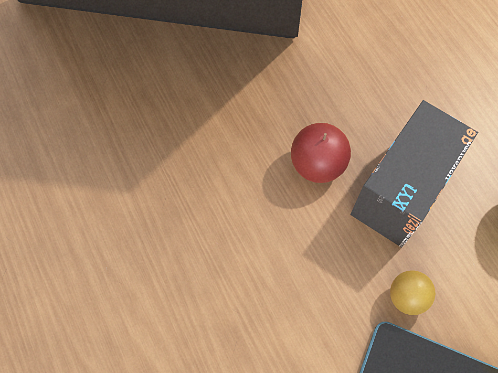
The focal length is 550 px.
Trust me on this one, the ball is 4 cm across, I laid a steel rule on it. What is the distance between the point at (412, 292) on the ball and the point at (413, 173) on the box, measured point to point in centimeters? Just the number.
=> 11
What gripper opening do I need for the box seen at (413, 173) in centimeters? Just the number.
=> 6
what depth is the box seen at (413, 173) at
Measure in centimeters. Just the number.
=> 51
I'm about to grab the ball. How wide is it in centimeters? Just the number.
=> 4
